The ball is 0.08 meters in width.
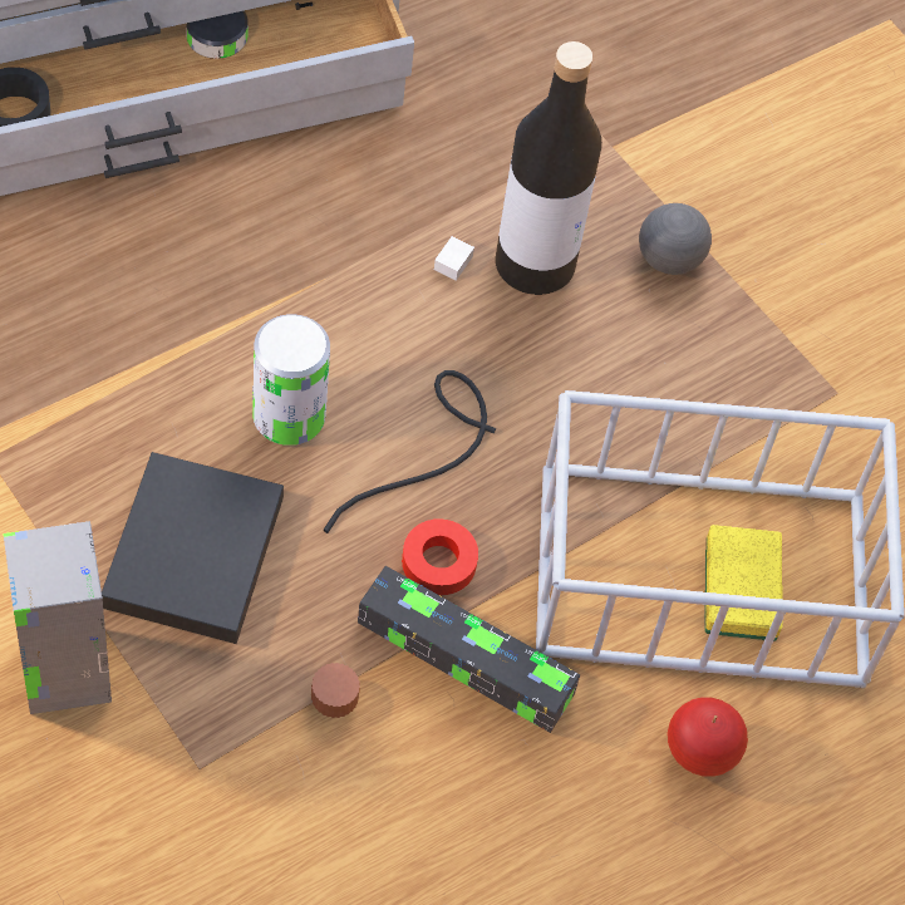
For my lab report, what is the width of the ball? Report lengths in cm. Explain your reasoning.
Physical size = 8.0 cm, as given
No estimate is needed, so the answer is 8.0 cm.
